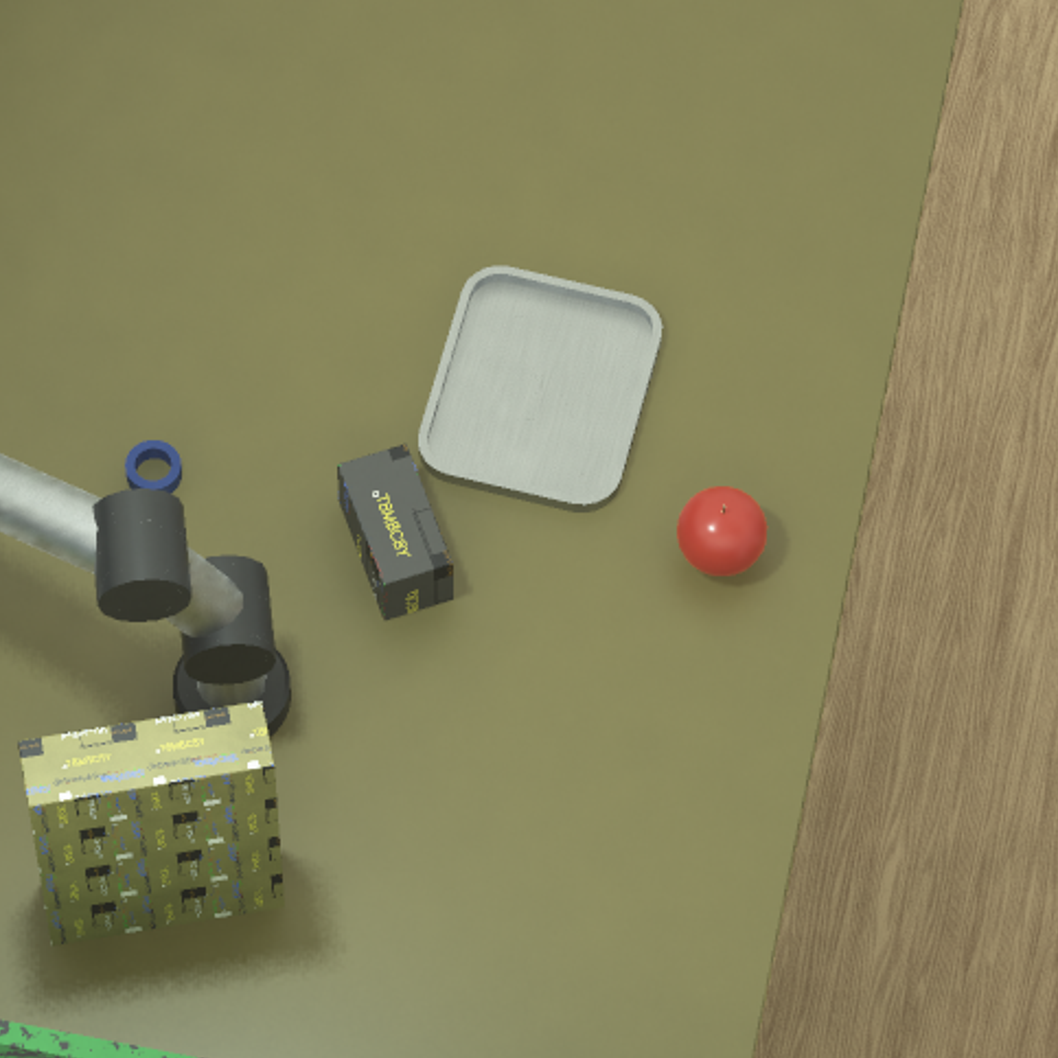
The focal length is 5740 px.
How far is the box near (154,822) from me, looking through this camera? Roughly 4.6 m.
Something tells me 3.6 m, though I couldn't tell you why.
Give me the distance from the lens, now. 4.6 m, roughly.
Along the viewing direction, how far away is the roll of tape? Around 4.98 m.
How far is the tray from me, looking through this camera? It's 5.02 m away.
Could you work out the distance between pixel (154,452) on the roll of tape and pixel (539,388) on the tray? That's roughly 0.34 m.
